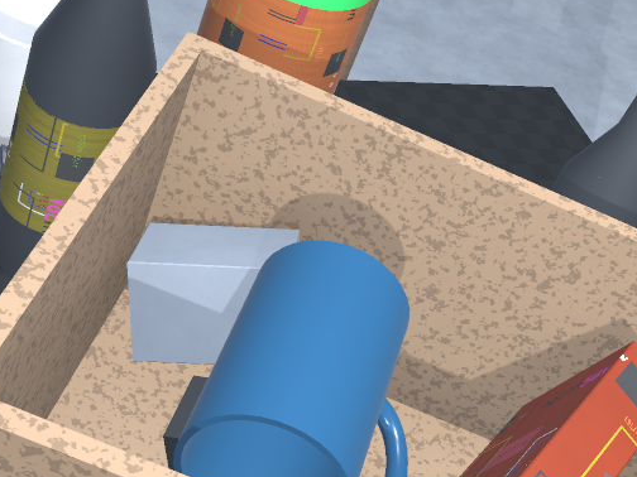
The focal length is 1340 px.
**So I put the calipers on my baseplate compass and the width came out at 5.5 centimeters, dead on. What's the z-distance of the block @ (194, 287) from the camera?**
Roughly 66.5 centimeters from the viewpoint.

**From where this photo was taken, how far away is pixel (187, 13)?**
Close to 229.8 centimeters.

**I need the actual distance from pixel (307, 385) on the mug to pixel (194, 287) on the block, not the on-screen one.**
16.1 centimeters or so.

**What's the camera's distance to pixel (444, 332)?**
It's about 71.9 centimeters away.

